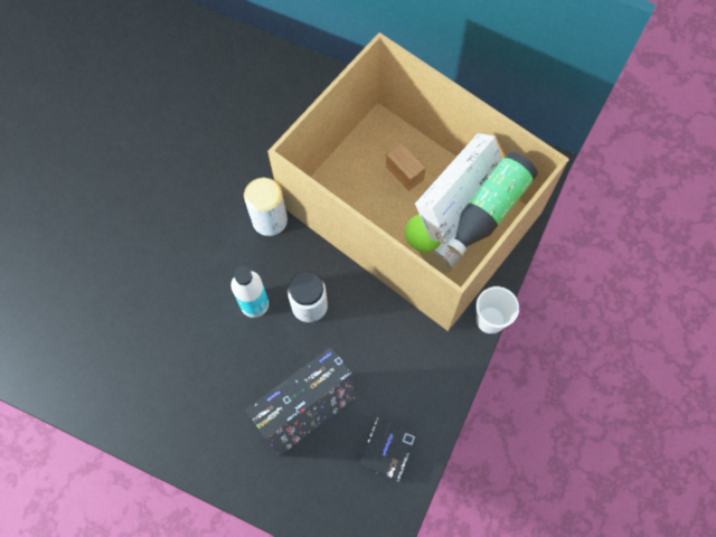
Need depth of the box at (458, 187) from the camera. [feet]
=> 4.5 ft
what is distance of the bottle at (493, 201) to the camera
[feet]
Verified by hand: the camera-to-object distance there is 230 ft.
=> That 230 ft doesn't fit this picture. I'd estimate 4.4 ft.
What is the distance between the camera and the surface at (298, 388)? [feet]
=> 4.1 ft
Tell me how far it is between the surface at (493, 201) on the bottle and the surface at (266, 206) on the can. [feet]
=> 1.3 ft
